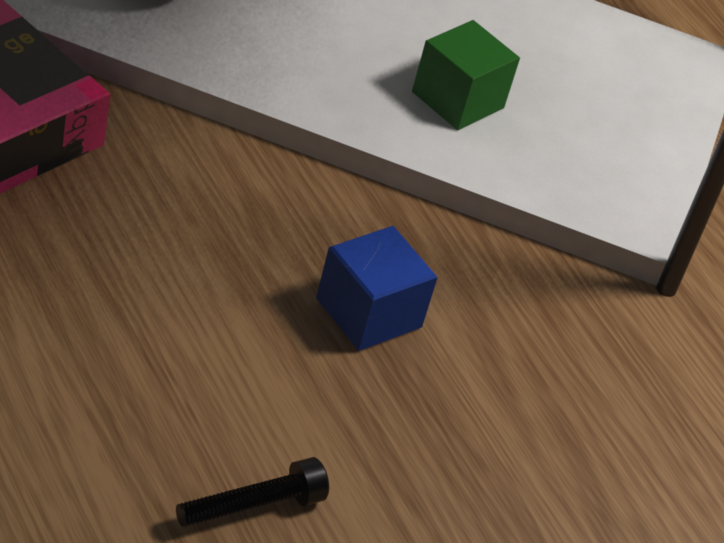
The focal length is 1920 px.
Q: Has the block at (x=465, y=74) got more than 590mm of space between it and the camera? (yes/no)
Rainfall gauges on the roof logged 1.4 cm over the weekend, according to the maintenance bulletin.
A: yes
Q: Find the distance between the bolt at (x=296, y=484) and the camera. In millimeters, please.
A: Roughly 636mm from the viewpoint.
